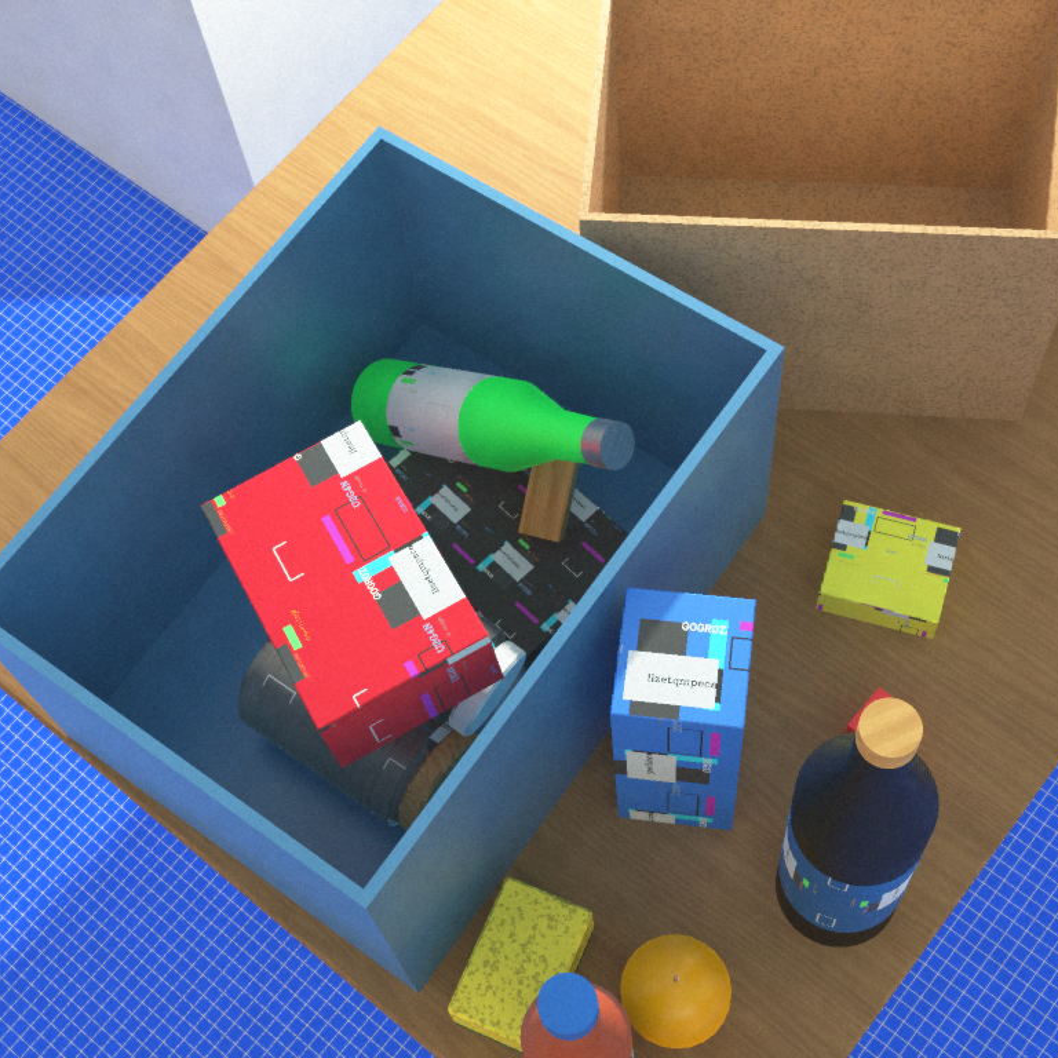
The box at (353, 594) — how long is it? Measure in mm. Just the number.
174

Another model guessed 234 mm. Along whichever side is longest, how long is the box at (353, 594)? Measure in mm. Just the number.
174

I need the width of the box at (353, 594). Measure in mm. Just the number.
105

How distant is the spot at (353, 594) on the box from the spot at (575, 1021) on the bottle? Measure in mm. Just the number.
272

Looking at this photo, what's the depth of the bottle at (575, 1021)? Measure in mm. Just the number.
875

